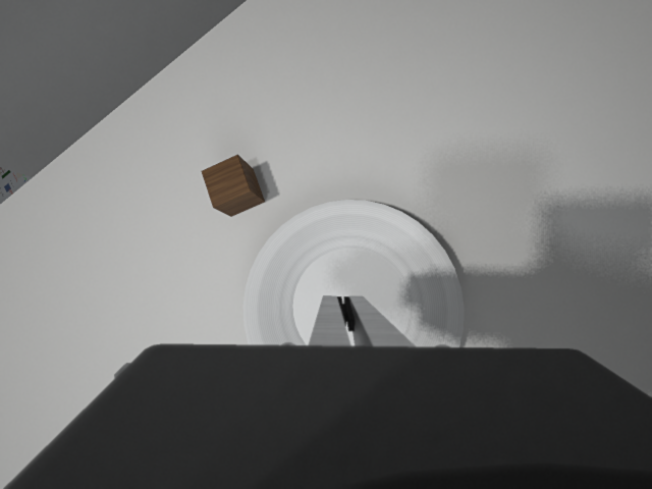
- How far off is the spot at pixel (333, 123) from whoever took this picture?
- 256 mm
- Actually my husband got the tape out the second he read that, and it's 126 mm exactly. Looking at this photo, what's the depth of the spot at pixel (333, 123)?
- 126 mm
